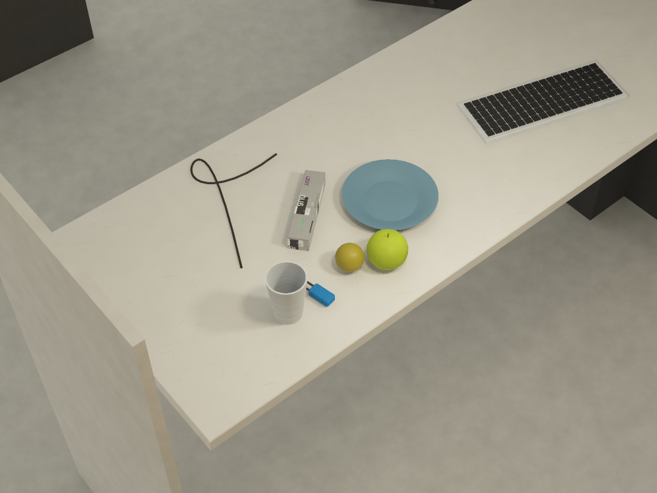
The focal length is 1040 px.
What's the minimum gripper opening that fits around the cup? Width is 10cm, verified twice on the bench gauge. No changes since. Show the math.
Actual size = 10.0 cm (from the question)
No estimate is needed, so the answer is 10.0 cm.
